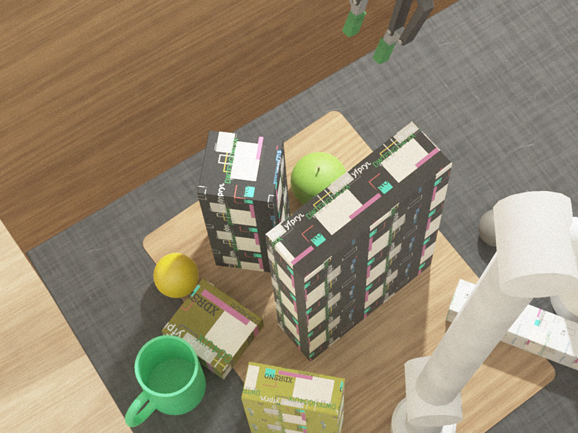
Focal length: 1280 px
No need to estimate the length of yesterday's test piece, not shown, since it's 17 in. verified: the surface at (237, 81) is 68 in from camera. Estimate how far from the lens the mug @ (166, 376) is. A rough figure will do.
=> 54 in
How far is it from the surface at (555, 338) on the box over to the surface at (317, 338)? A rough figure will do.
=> 10 in
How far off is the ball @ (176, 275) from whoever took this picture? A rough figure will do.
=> 54 in
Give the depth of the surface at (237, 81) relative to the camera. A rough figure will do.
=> 68 in
